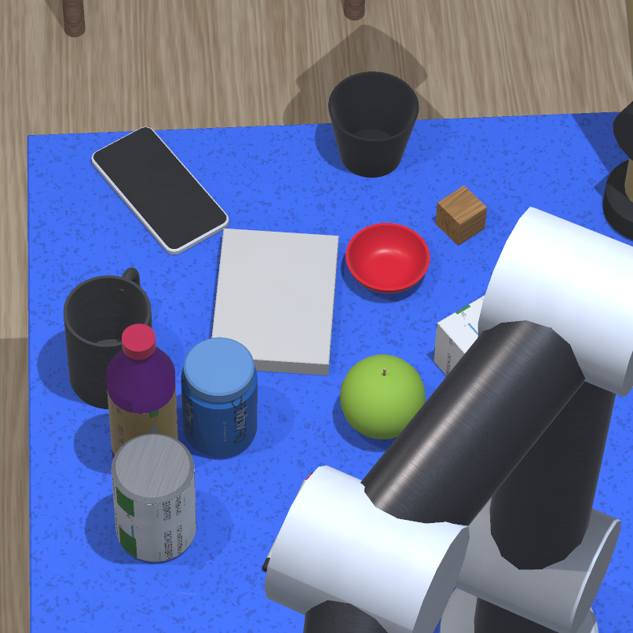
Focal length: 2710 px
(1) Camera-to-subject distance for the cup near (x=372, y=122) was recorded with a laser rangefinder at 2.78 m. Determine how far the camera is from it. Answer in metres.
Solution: The camera is 2.78 m from the cup near (x=372, y=122).
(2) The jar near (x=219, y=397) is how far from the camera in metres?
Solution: Depth: 2.47 m.
